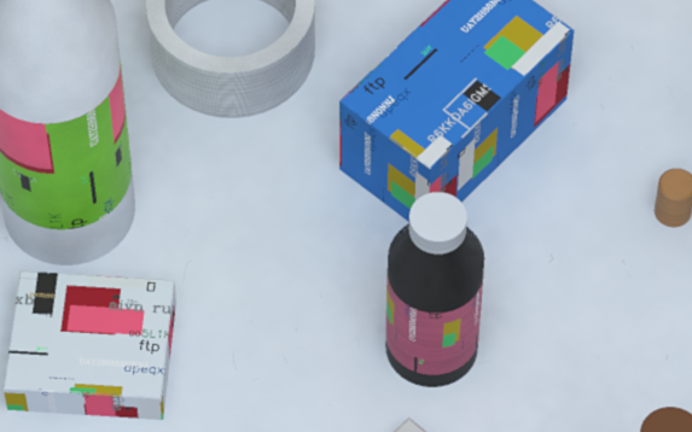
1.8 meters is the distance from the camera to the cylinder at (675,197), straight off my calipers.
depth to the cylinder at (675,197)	1.8 meters
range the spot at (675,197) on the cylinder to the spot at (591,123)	0.09 meters
